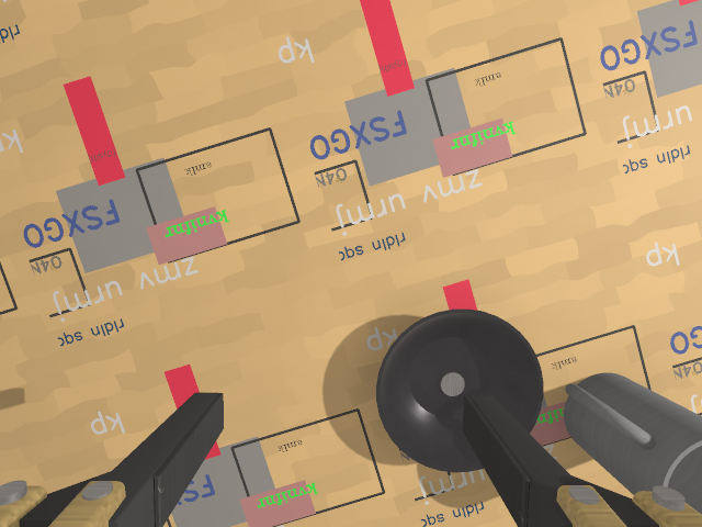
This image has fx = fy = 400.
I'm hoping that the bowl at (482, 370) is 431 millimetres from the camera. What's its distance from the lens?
about 349 millimetres

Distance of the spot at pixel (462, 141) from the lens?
about 338 millimetres

